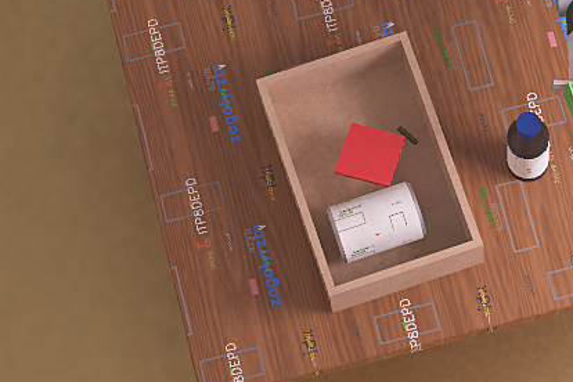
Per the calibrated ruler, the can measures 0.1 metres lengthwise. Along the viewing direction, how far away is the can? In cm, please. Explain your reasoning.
Real size ≈ 10.0 cm (given)
Edges: (334, 236), (418, 208)
Size in pixels = √((418 − 334)² + (236 − 208)²) = 89 px
Focal length ≈ 2940 px
Distance = focal length × real size ÷ size in pixels = 2940 × 10.0 ÷ 89 = 330.3 cm
